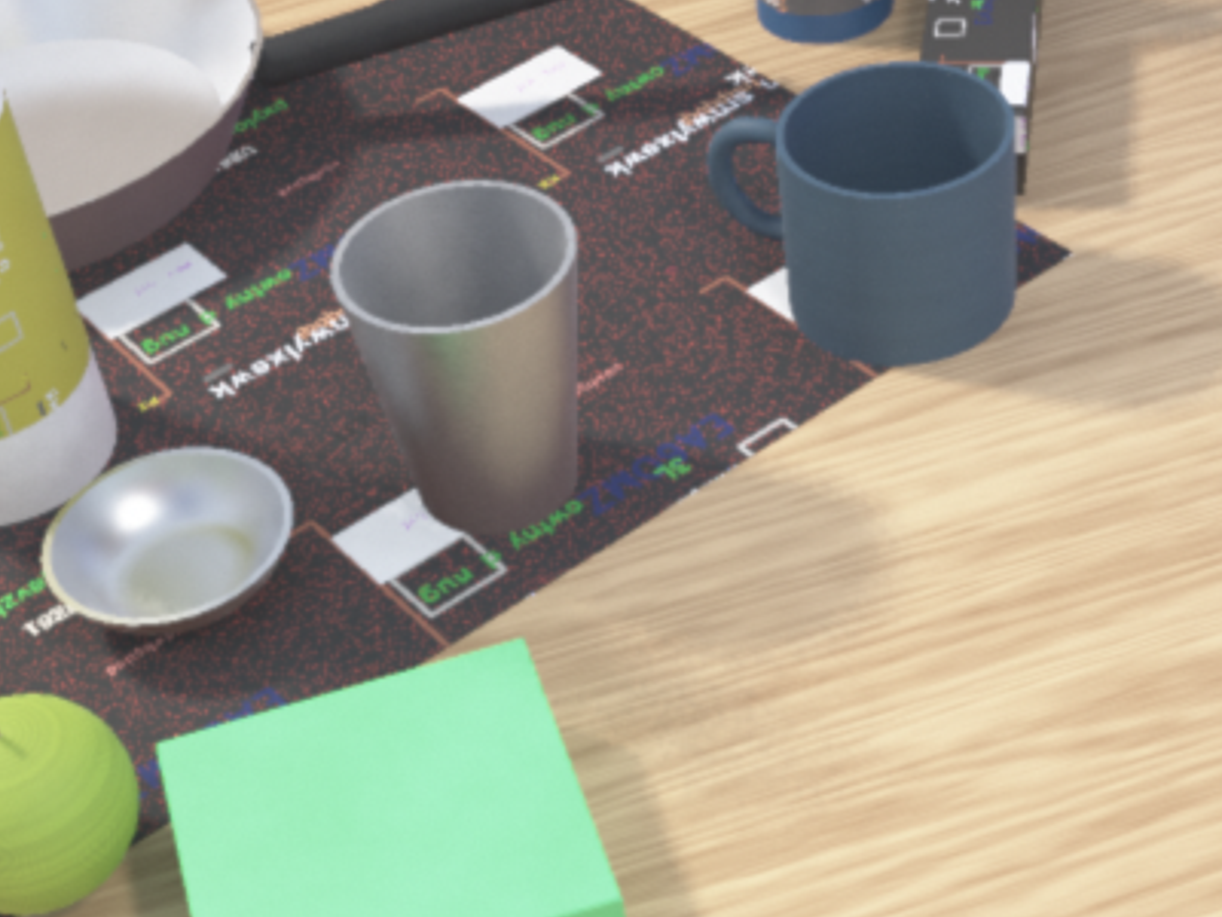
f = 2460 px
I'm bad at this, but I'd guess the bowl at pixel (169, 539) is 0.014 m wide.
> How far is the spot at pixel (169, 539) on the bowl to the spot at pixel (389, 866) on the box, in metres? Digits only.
0.22
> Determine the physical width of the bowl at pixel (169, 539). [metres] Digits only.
0.09
